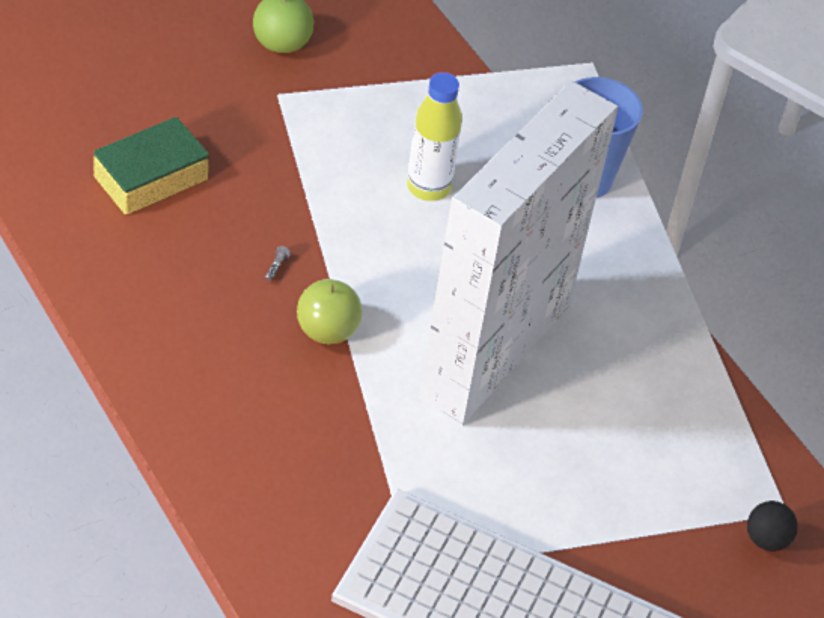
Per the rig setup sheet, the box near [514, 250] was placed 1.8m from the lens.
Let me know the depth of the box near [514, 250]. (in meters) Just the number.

1.8

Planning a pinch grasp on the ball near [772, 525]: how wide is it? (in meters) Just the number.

0.05

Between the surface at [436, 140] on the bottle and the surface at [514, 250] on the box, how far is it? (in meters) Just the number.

0.3

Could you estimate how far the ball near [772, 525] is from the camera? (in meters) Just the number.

1.86

